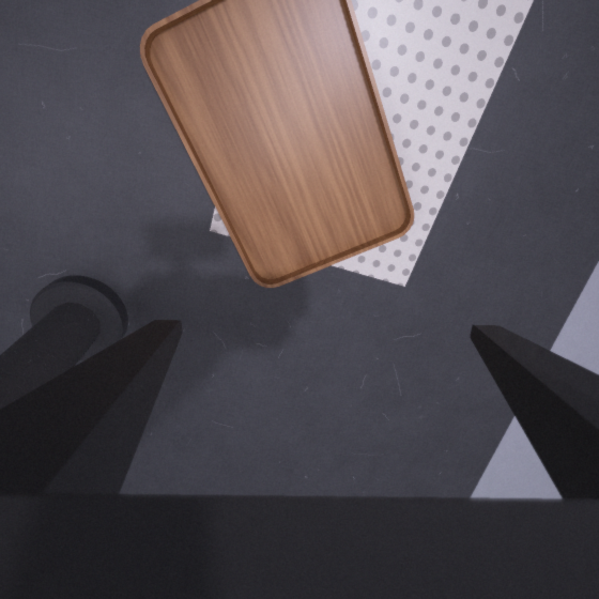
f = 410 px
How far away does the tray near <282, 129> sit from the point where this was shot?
I'd estimate 35.8 centimetres.
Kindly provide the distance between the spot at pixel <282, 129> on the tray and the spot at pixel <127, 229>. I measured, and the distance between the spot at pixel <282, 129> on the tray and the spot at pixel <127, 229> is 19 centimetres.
I get 19 centimetres.
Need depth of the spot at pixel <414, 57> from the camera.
The camera is 37.1 centimetres from the spot at pixel <414, 57>.
